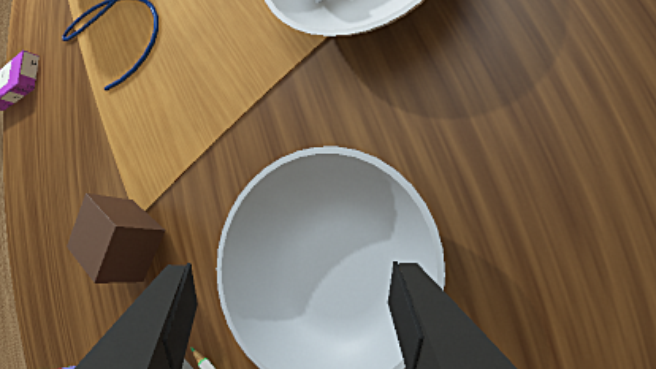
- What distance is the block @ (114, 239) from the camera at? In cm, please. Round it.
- 23 cm.
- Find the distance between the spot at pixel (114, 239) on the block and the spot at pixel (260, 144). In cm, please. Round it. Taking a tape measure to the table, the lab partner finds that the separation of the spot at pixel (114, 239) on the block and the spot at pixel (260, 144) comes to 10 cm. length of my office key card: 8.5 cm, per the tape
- 10 cm.
